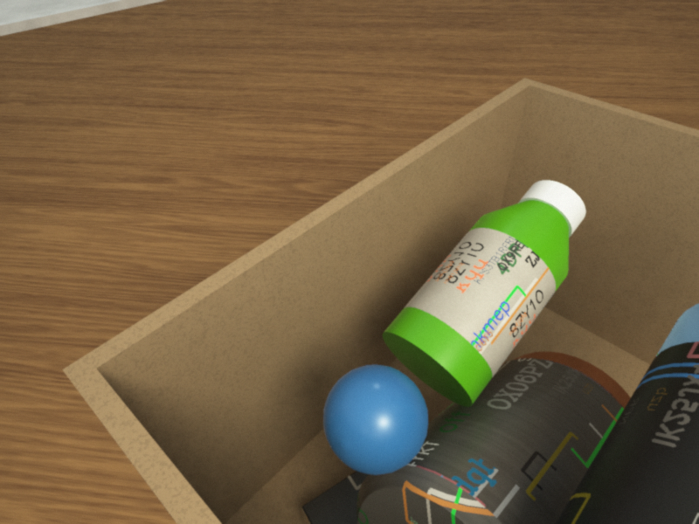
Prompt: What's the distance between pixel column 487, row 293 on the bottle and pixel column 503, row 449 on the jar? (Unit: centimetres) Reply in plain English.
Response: It's about 6.1 cm.

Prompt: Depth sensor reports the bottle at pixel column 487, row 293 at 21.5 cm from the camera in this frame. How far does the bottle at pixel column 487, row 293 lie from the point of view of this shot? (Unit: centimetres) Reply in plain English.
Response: Using the given value, 21.5 cm.

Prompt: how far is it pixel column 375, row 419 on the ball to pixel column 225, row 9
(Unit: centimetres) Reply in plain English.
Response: 105.9 cm

